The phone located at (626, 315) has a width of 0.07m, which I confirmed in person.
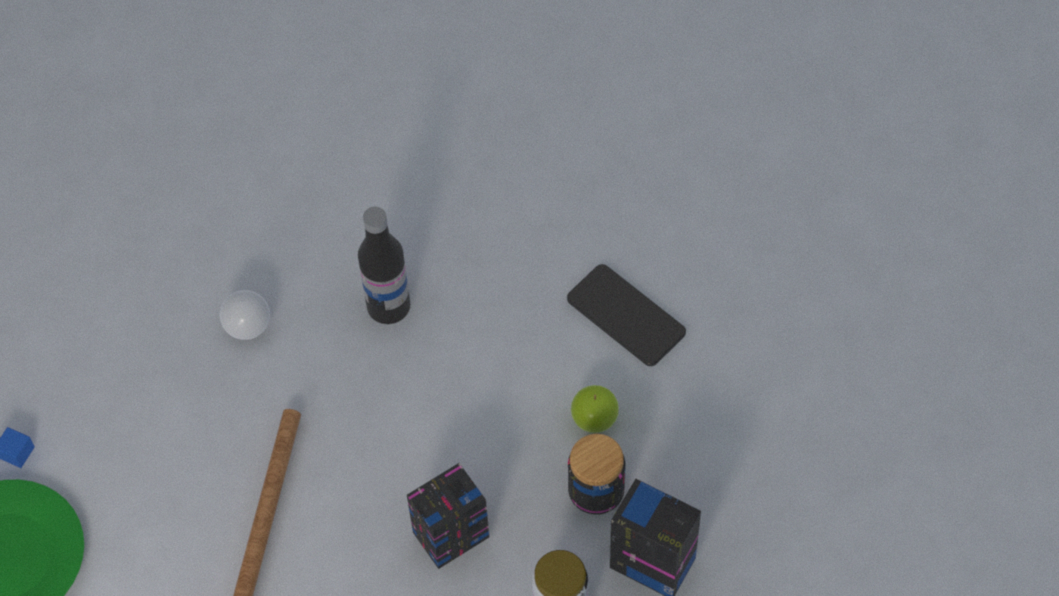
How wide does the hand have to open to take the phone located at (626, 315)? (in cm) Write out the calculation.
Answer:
Real size = 7.0 cm, as given
No estimate is needed, so the answer is 7.0 cm.
